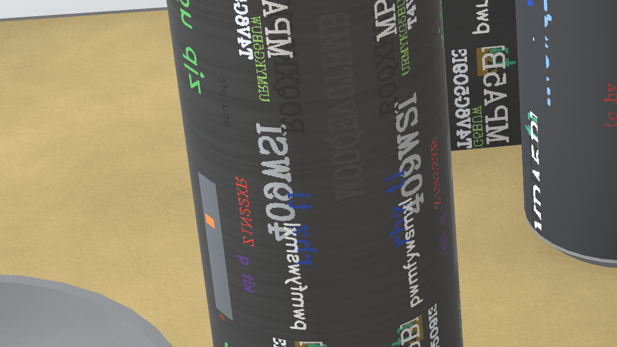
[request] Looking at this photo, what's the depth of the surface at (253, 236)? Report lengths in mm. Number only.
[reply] 421
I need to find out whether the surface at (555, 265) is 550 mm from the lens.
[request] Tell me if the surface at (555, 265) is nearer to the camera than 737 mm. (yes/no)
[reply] yes
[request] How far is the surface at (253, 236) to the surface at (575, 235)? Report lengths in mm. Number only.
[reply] 125
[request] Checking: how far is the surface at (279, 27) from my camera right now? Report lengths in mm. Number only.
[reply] 394
